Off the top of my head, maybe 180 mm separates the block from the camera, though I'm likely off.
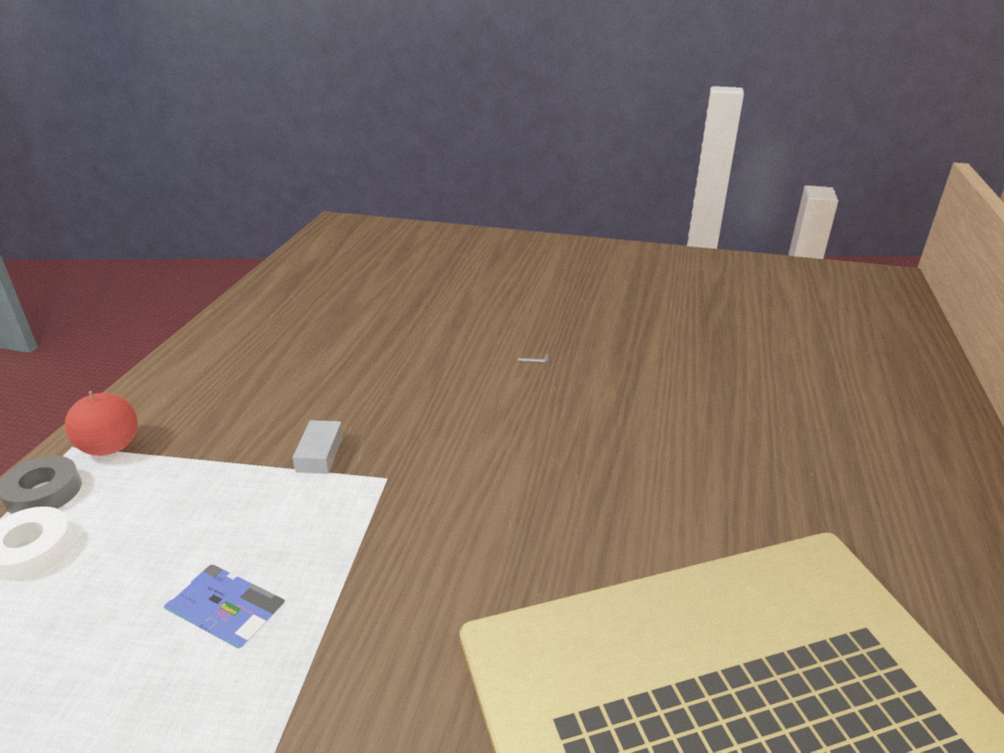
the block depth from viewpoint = 757 mm
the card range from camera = 613 mm
